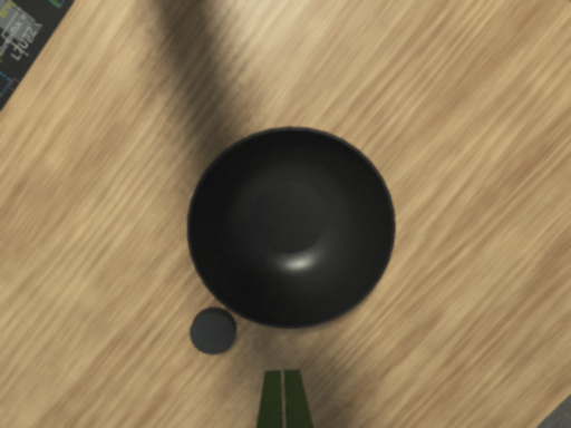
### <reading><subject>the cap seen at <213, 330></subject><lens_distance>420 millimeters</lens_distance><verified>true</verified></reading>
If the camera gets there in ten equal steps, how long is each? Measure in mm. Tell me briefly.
That comes to 42 millimeters.

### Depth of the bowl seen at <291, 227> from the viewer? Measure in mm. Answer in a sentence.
The camera is separated from the bowl seen at <291, 227> by 412 millimeters.

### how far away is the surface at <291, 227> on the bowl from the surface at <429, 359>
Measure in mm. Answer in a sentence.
The straight-line distance between the surface at <291, 227> on the bowl and the surface at <429, 359> is 201 millimeters.

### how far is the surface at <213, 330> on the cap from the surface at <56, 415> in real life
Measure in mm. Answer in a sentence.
The direct distance between the surface at <213, 330> on the cap and the surface at <56, 415> works out to 196 millimeters.

